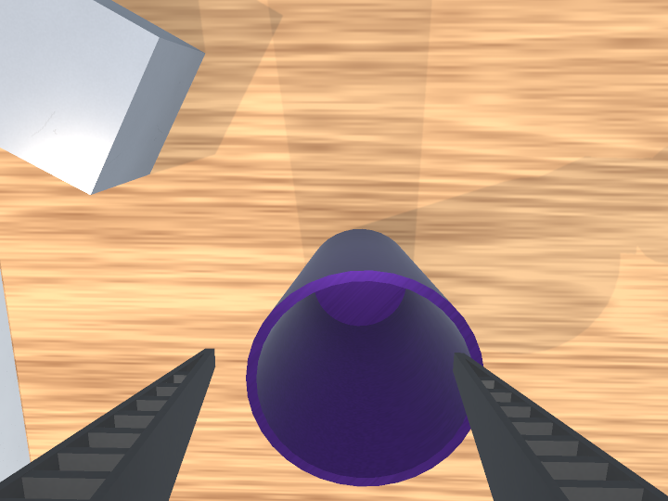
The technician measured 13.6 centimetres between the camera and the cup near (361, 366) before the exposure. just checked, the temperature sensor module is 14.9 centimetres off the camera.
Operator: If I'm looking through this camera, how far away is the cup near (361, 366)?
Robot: 13.6 centimetres.
